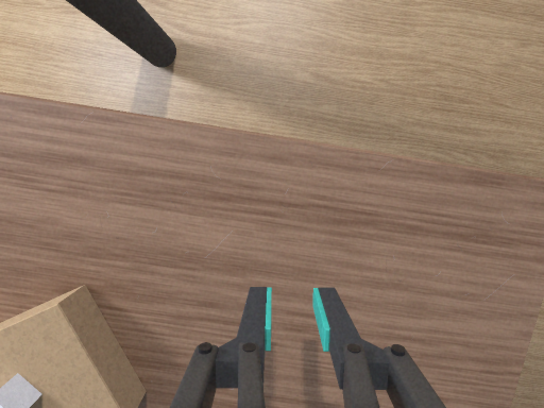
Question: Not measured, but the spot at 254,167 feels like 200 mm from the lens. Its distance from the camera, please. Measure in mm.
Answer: 231 mm

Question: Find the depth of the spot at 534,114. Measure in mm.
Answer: 954 mm

